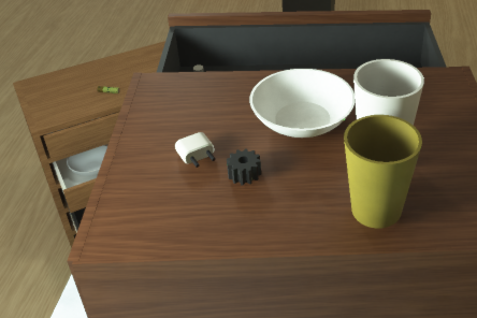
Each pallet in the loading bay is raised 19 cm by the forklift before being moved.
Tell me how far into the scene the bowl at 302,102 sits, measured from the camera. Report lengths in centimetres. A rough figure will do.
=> Relative to the camera, the bowl at 302,102 sits at a depth of 76 cm.
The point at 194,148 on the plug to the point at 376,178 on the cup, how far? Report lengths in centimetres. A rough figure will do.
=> A string stretched from the point at 194,148 on the plug to the point at 376,178 on the cup would measure 22 cm.
